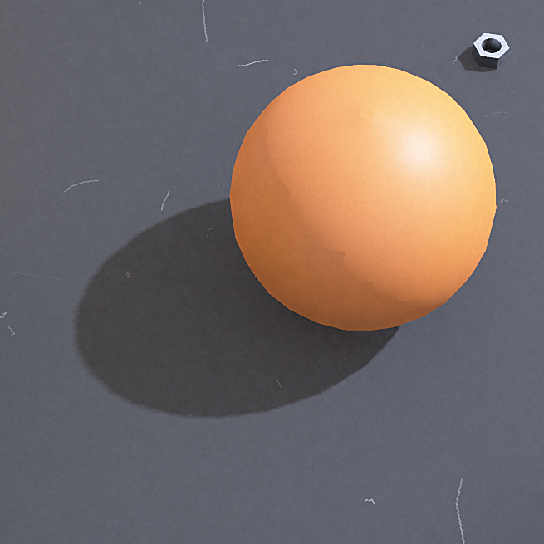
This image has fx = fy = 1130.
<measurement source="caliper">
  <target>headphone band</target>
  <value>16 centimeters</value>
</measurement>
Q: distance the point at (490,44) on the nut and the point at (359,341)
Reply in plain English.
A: The segment joining the point at (490,44) on the nut and the point at (359,341) has a length of 11.3 centimeters.
